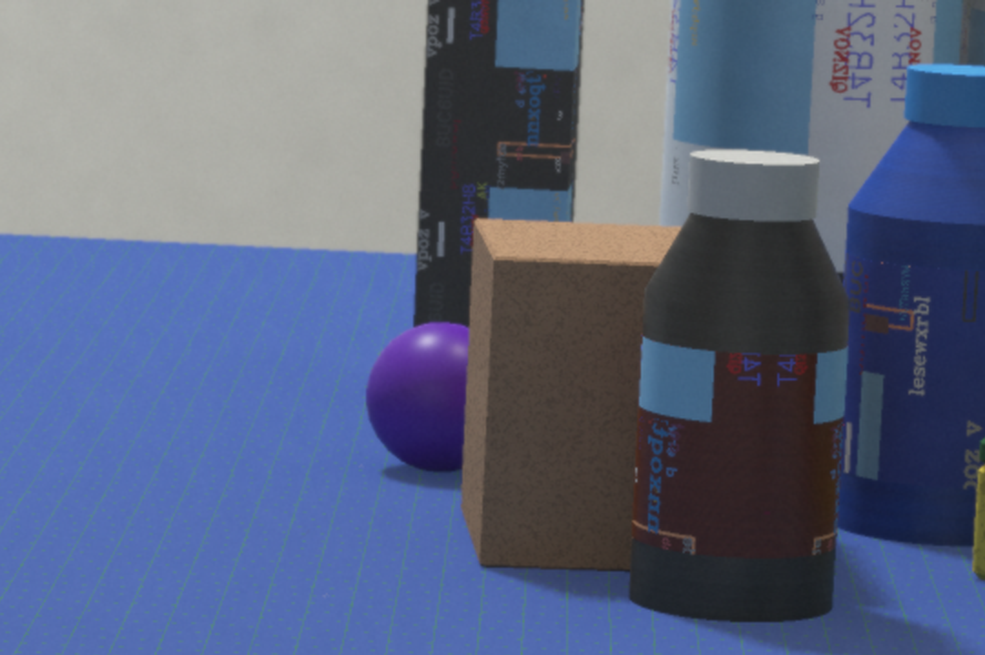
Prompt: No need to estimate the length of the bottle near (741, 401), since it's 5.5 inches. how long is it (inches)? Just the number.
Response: 5.5

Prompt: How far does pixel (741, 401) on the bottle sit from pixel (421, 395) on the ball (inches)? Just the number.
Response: 9.6

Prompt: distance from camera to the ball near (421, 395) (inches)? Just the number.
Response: 65.8

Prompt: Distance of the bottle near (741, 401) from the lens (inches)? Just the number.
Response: 57.1

